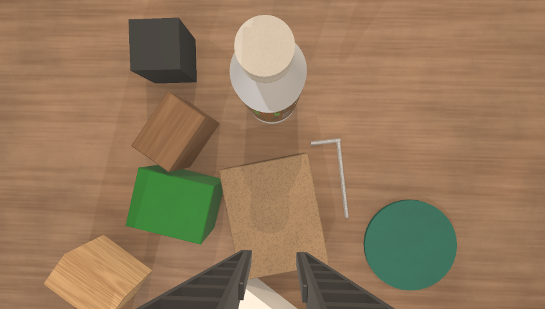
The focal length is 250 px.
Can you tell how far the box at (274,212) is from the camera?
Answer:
22.7 centimetres
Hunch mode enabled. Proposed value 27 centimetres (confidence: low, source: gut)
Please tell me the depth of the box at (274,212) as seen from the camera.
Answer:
22.7 centimetres
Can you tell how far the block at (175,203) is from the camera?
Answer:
21.4 centimetres
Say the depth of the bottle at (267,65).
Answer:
12.4 centimetres
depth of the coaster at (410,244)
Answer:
25.3 centimetres
